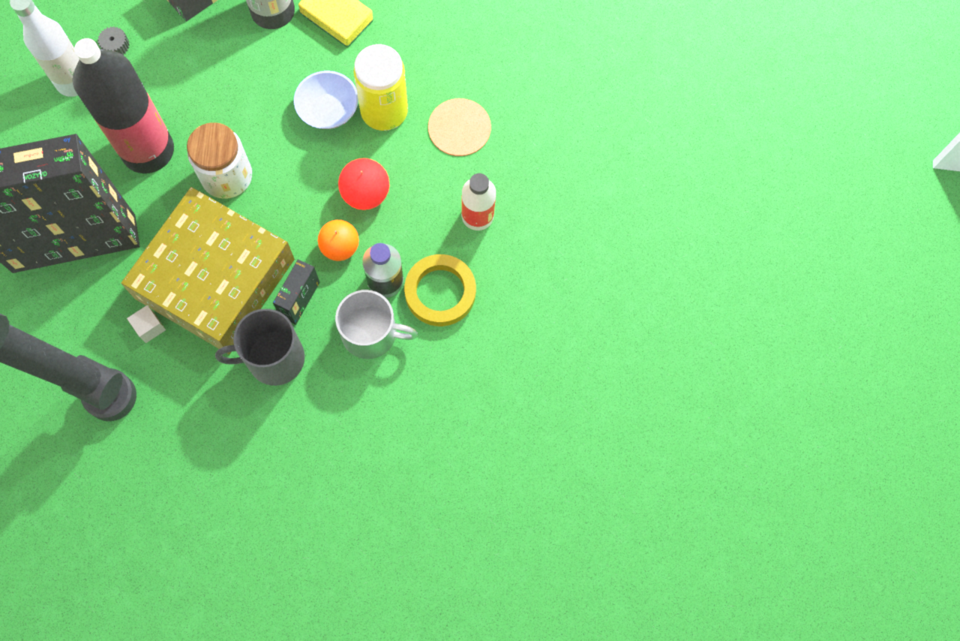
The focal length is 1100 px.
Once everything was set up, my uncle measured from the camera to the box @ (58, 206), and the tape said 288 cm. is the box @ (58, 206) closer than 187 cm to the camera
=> no
